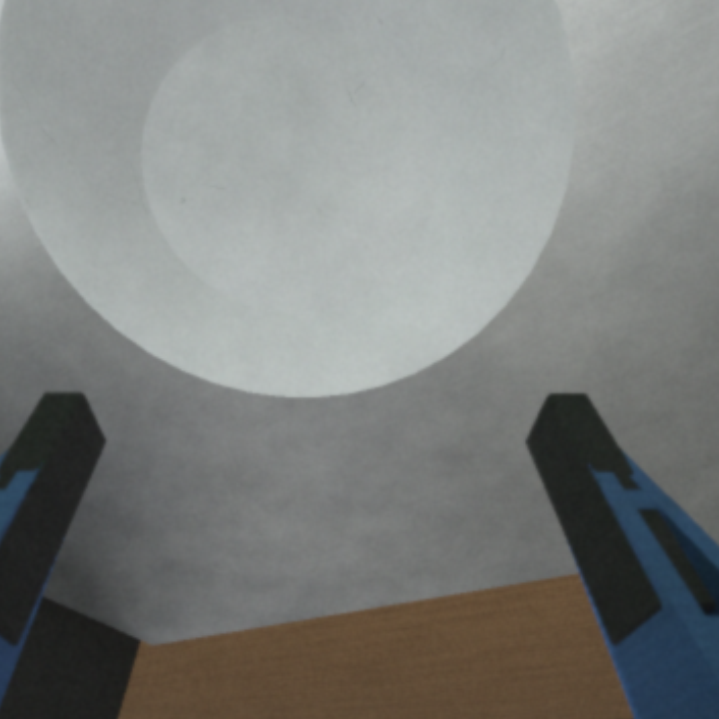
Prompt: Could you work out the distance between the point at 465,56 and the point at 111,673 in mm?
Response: 719

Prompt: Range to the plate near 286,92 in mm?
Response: 165

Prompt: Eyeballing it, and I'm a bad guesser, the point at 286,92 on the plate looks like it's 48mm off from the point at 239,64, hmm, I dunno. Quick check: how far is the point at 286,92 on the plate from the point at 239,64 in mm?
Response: 18

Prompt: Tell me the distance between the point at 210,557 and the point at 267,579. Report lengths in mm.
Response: 66

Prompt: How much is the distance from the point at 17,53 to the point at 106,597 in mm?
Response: 514

